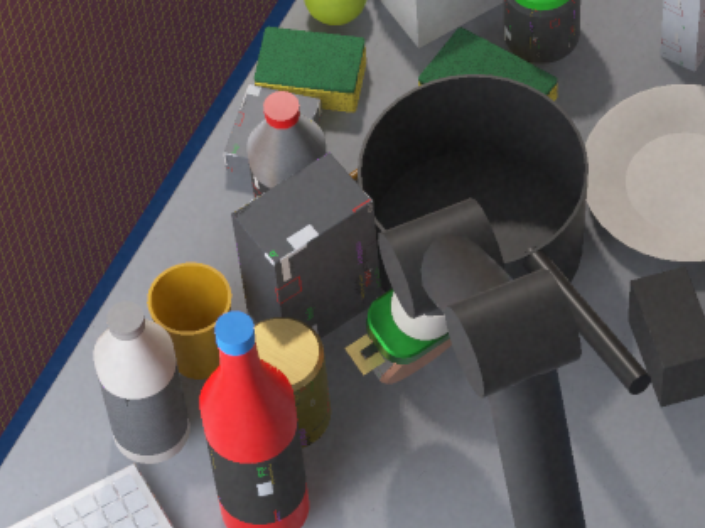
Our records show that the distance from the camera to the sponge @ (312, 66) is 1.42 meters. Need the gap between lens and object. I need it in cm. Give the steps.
Depth = 142.0 cm (as stated)
So the depth is 142.0 cm.
